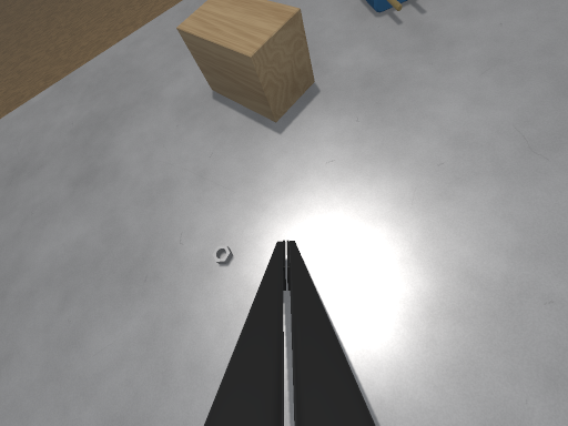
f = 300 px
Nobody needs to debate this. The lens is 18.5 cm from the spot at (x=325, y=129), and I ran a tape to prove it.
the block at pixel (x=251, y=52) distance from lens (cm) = 15.6
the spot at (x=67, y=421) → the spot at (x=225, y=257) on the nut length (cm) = 10.8
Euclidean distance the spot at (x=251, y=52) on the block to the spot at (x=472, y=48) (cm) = 13.6
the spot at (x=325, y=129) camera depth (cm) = 18.5
